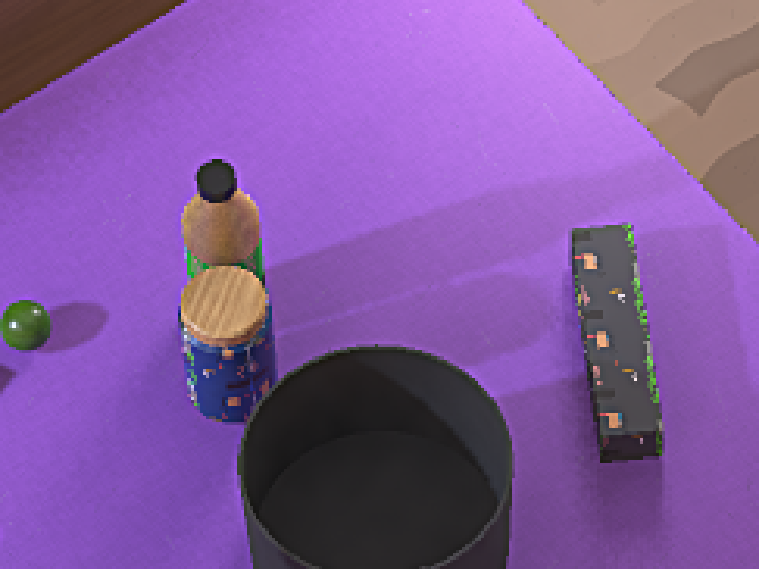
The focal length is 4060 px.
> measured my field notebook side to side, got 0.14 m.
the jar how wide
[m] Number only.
0.07
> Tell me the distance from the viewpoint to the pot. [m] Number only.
3.04
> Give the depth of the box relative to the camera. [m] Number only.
3.07
